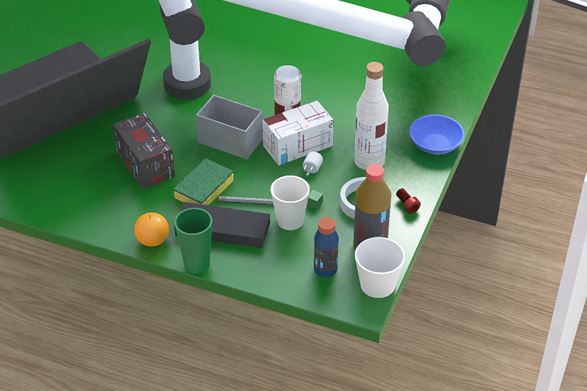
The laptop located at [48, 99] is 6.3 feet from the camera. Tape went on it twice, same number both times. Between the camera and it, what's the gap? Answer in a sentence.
The z-distance from the camera to the laptop located at [48, 99] is 6.3 feet.
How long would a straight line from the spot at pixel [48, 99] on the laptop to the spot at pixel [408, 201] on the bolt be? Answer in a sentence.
The segment joining the spot at pixel [48, 99] on the laptop and the spot at pixel [408, 201] on the bolt has a length of 2 feet.
